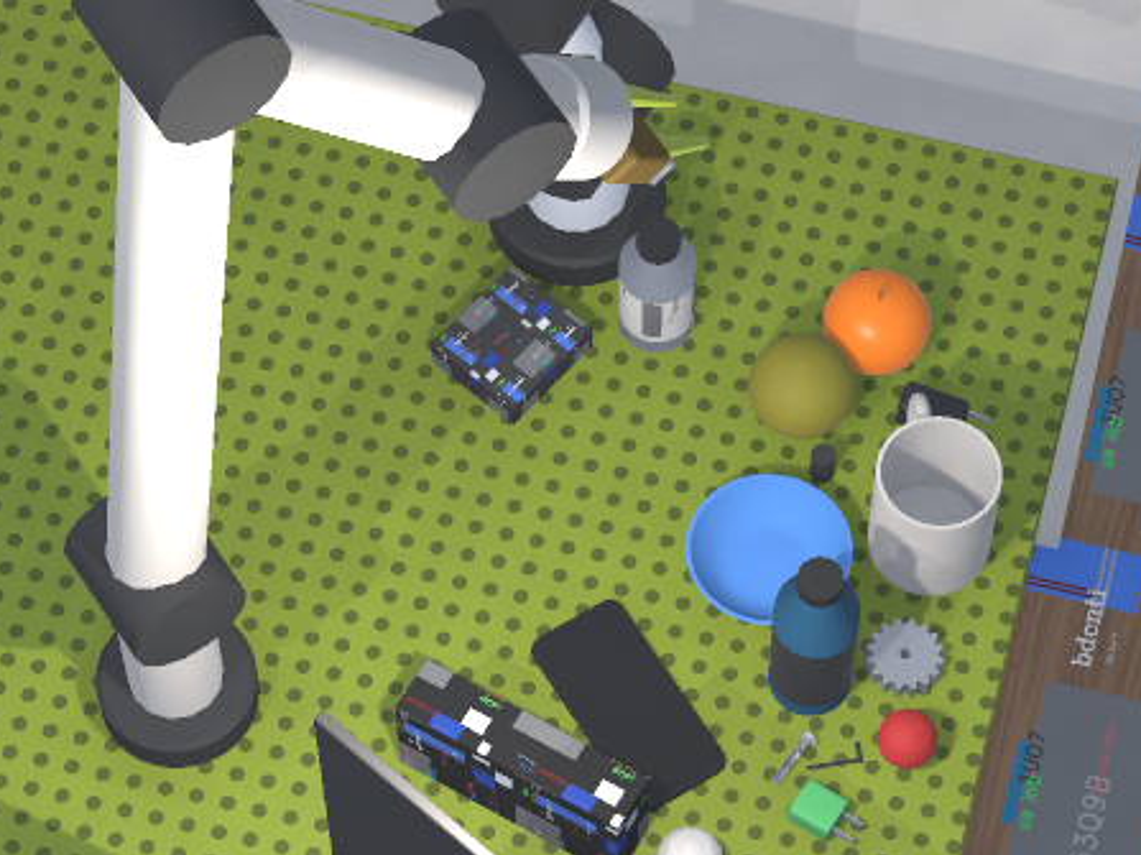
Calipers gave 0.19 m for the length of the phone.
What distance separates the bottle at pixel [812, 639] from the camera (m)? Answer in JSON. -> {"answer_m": 3.94}
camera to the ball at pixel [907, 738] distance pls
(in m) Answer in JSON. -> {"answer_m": 4.02}
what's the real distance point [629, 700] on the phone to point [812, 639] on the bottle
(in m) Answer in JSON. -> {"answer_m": 0.21}
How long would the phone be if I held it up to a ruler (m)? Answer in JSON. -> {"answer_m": 0.19}
